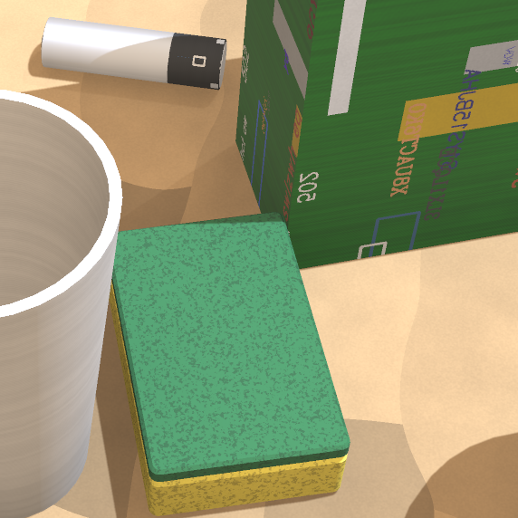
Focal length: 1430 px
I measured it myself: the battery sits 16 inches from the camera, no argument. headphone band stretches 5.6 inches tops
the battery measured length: 2.1 inches.
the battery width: 0.6 inches.
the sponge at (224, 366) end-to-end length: 2.8 inches.
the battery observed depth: 16 inches.
